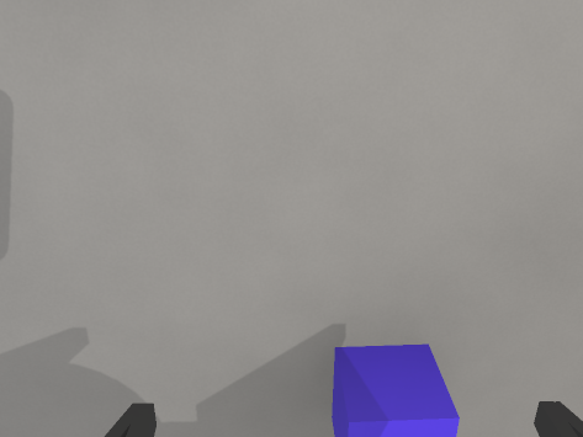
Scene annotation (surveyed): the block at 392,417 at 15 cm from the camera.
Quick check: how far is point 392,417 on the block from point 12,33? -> 13.6 cm
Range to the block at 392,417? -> 15 cm
